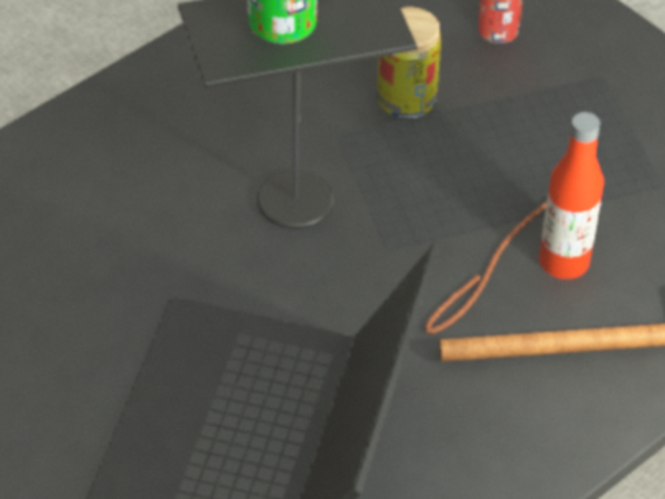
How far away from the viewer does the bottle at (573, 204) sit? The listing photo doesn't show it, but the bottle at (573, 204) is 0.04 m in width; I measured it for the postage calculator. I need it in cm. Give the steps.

True size = 4.0 cm (from the question)
Edges: (548, 191), (599, 199)
Apparent size = √((599 − 548)² + (199 − 191)²) = 52 px
Focal length ≈ 2090 px
Distance = focal length × true size / apparent size = 2090 × 4.0 / 52 = 160.8 cm
